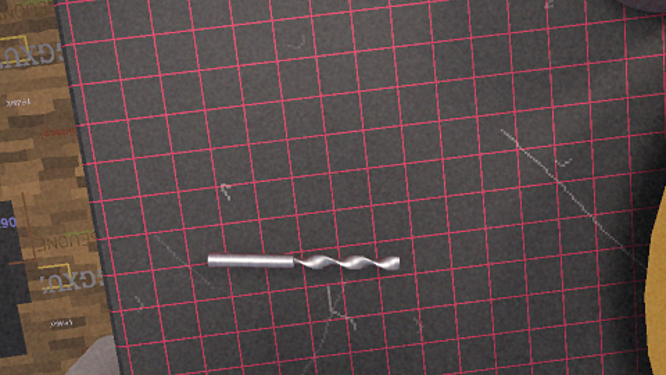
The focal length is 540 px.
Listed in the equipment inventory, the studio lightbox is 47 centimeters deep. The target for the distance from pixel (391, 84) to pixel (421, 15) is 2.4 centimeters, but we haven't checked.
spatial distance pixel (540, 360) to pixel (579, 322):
1.7 centimeters
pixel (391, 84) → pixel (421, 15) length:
2.1 centimeters
